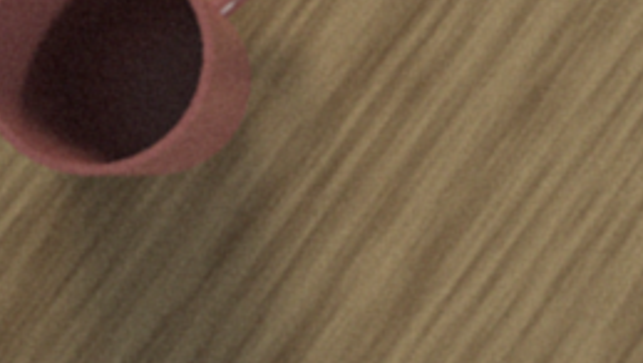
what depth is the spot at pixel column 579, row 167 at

37 cm.

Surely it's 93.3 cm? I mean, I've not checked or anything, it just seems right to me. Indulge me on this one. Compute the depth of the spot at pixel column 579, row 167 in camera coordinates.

37 cm.

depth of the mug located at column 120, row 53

37.8 cm.

